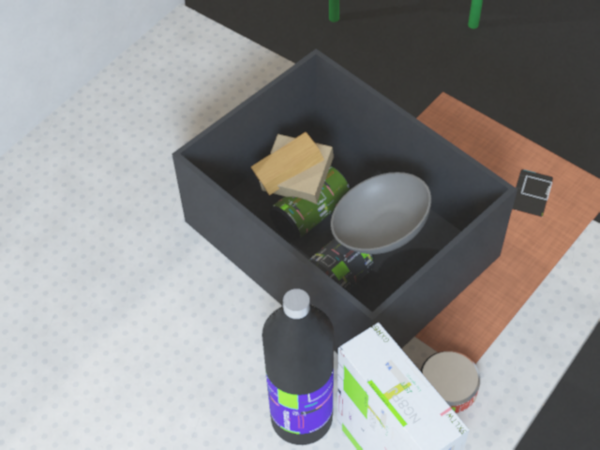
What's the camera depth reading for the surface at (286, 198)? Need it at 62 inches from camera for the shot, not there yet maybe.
60.9 inches
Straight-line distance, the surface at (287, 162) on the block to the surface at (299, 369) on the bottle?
16.7 inches
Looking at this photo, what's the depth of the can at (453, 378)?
54.9 inches
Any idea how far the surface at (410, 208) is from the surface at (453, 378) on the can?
10.2 inches
